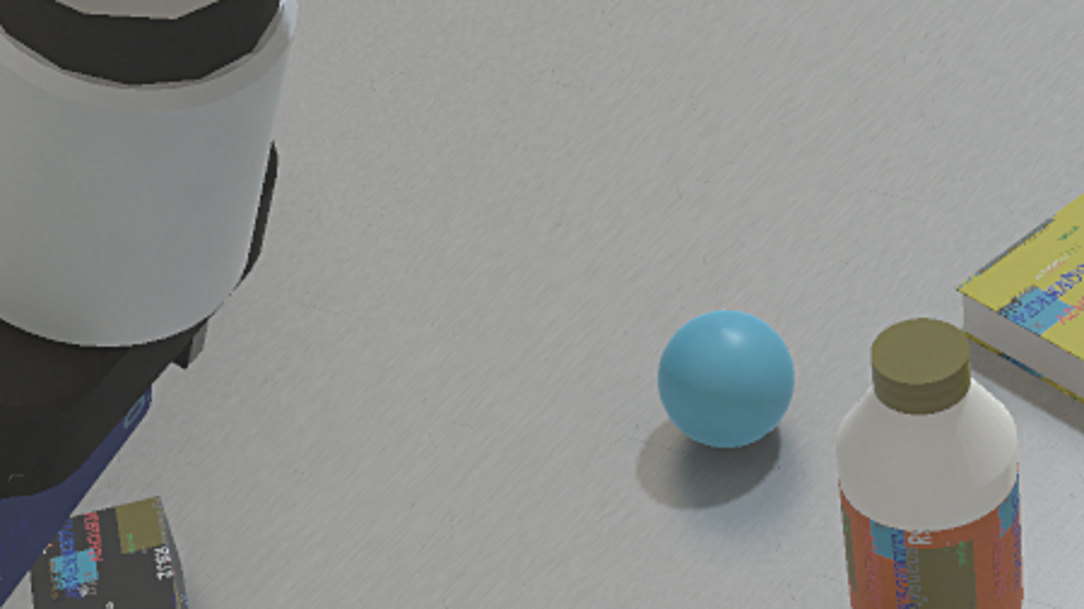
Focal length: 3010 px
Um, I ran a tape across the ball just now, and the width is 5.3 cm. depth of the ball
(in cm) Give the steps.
Actual size ≈ 5.3 cm (as stated)
Opposite edges: (658, 379), (793, 379)
Size in the image = 793 − 658 = 135 px
Depth = focal length × actual size ÷ size in the image = 3010 × 5.3 ÷ 135 = 118.2 cm
